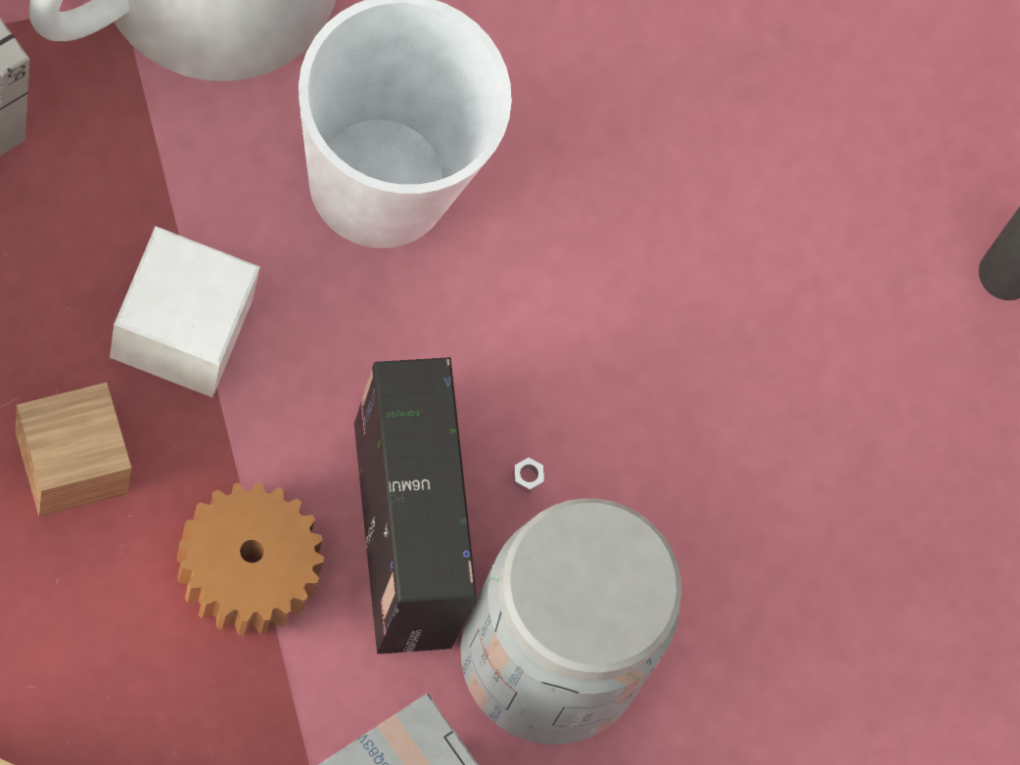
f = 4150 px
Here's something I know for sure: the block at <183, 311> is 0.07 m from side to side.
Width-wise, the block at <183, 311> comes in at 0.07 m.
